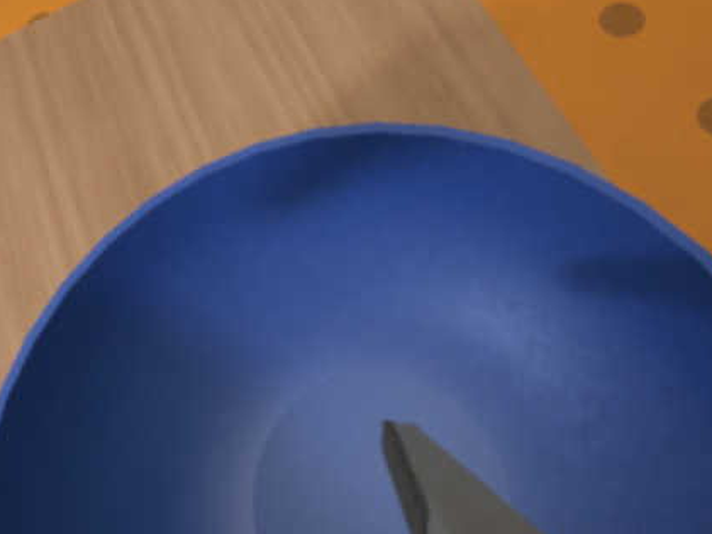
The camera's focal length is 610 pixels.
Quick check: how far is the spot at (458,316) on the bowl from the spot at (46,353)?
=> 122 mm
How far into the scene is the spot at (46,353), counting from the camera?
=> 158 mm
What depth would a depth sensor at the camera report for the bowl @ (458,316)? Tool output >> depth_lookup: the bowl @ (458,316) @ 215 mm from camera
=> 215 mm
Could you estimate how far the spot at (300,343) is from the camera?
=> 223 mm
